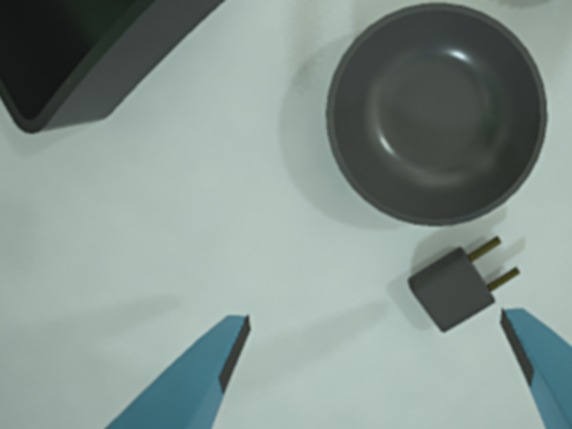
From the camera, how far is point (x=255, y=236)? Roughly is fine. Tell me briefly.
It's about 8 in away.
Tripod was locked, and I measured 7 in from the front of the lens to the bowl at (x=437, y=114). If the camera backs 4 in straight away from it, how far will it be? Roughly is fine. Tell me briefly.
That would be 11 in.
